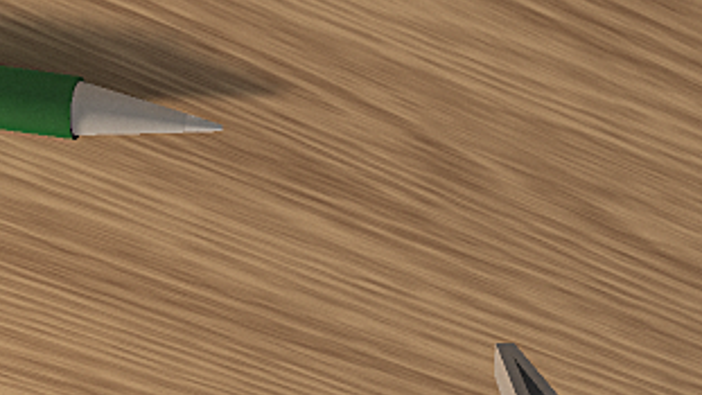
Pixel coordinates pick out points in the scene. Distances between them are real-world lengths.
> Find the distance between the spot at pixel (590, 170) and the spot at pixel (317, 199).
7 centimeters
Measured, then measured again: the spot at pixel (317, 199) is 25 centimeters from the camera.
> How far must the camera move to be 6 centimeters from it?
19 centimeters
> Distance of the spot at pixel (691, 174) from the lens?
24 centimeters
